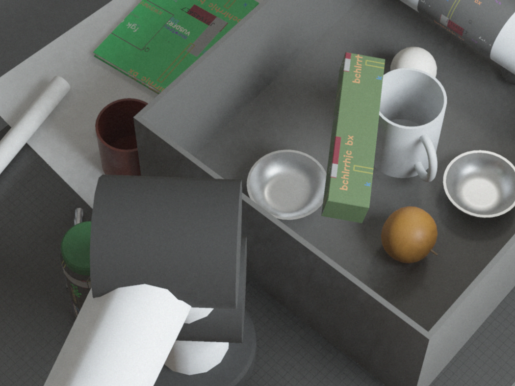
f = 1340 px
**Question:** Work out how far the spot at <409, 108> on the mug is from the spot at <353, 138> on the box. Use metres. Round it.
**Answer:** 0.2

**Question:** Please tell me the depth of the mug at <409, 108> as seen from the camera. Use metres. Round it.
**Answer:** 1.6

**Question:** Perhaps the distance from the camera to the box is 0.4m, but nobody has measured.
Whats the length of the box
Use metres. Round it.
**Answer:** 0.2

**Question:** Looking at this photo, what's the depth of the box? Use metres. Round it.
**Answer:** 1.5

